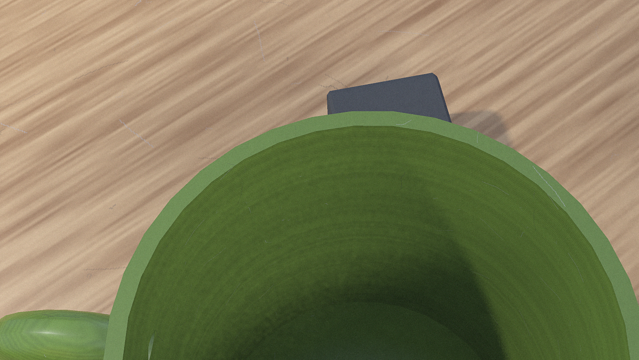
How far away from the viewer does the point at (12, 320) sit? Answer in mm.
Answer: 148
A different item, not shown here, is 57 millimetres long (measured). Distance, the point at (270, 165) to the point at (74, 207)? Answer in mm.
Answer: 121
